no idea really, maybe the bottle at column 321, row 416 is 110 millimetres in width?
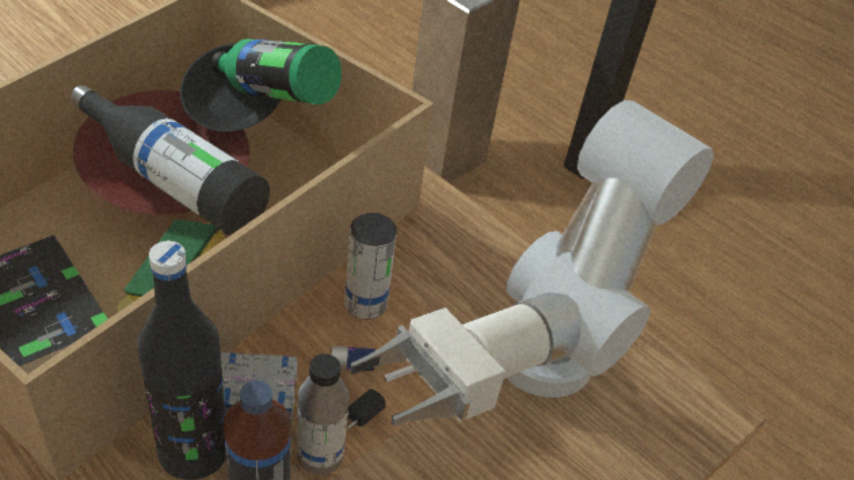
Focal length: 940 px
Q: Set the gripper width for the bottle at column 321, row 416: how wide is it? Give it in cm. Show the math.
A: Depth ≈ 93.3 cm
Endpoints: (297, 414), (346, 414)
Apparent span = 346 - 297 = 49 px
True span = depth · apparent span / focal length = 93.3 · 49 / 940 = 4.9 cm
